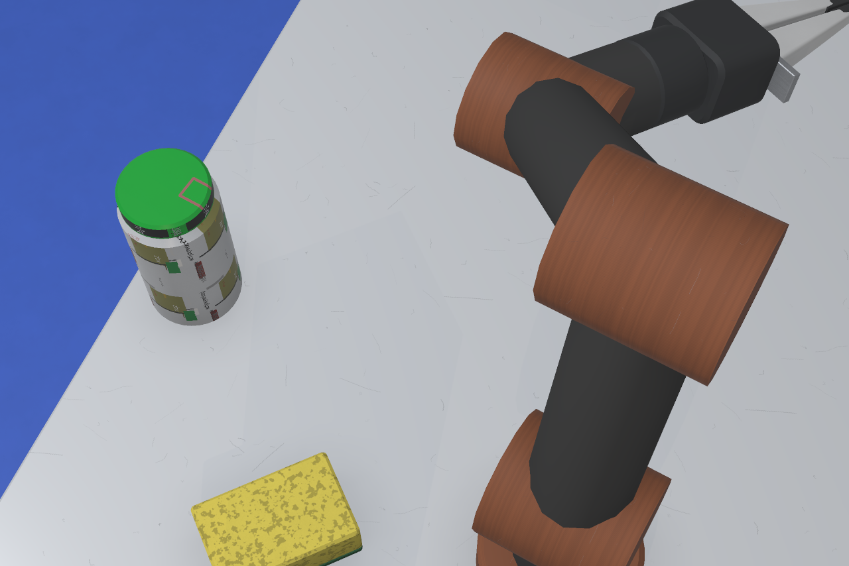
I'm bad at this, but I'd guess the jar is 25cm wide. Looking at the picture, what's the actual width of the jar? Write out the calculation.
Distance from the camera: about 87.7 cm
Edges: (133, 255), (226, 218)
Apparent size = sqrt((226 - 133)^2 + (255 - 218)^2) = 100 px
Focal length: about 1370 px
Actual size = distance from the camera * apparent size / focal length = 87.7 * 100 / 1370 = 6.4 cm
